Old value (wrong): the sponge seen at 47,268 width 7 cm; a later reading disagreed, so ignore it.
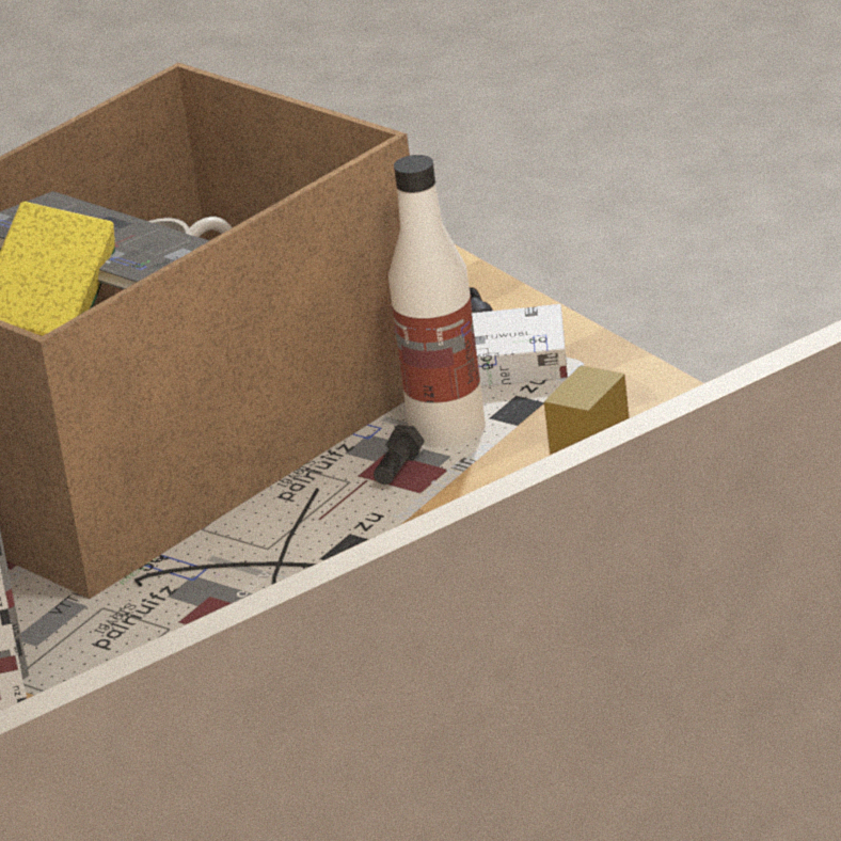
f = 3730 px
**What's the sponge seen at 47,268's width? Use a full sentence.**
For the sponge seen at 47,268, the width is 8 cm.

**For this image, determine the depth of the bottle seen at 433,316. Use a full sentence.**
The distance from the camera to the bottle seen at 433,316 is 283 cm.

